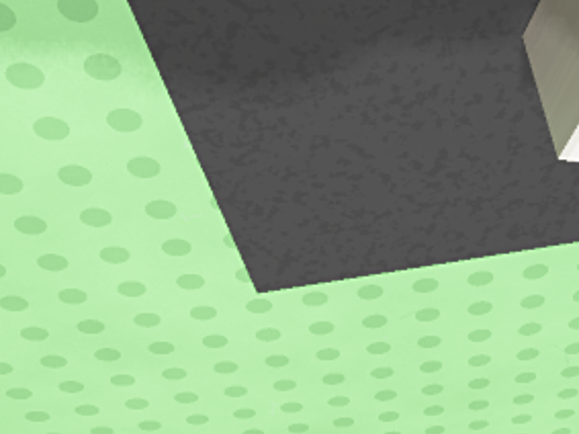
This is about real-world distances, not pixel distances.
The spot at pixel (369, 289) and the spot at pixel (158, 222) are 7.5cm apart.
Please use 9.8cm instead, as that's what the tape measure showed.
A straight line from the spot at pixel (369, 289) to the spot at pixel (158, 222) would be 9.8cm long.
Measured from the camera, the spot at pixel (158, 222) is 36.2cm away.
